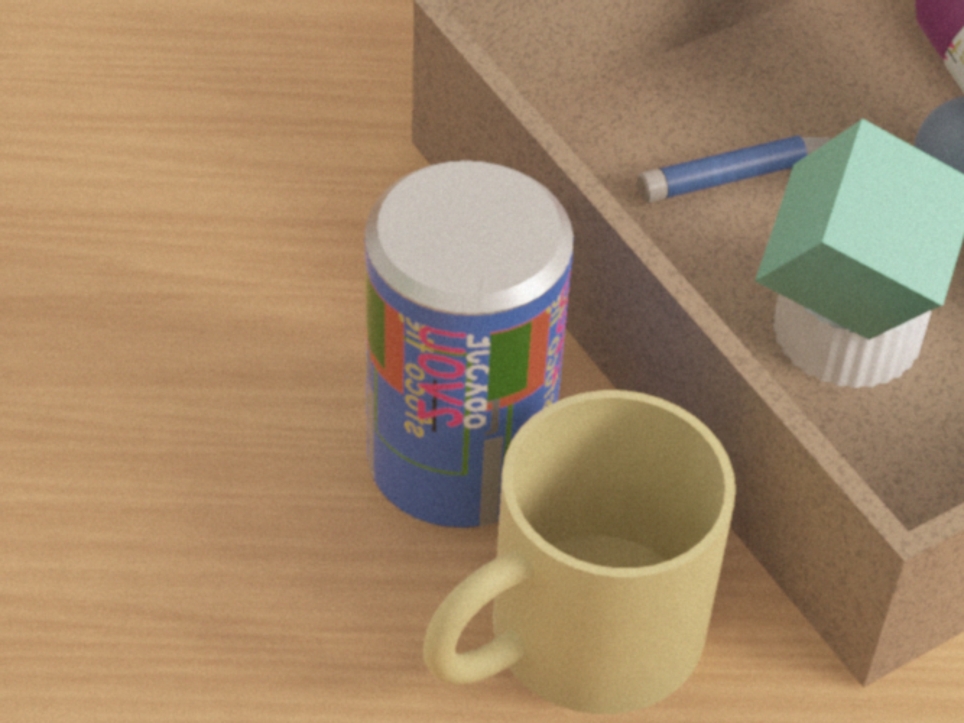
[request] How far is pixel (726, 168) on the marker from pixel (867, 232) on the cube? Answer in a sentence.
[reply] Between pixel (726, 168) on the marker and pixel (867, 232) on the cube, the distance is 13.8 centimetres.
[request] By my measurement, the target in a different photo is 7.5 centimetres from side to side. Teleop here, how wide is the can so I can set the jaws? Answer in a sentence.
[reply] For the can, the width is 6.4 centimetres.
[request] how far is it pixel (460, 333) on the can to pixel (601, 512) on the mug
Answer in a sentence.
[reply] The straight-line distance between pixel (460, 333) on the can and pixel (601, 512) on the mug is 10.4 centimetres.
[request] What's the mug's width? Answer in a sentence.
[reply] In reality, the mug is 7.1 centimetres wide.
